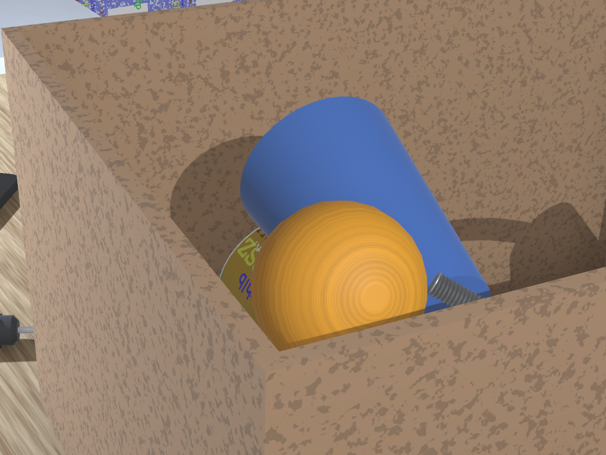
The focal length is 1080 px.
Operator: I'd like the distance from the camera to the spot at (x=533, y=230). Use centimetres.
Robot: 72.4 cm or so.
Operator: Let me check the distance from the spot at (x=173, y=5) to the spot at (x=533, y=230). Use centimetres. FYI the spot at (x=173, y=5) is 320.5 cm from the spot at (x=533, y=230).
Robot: From what you told me, 320.5 cm.
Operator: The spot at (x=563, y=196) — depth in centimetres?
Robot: Depth: 72.3 cm.
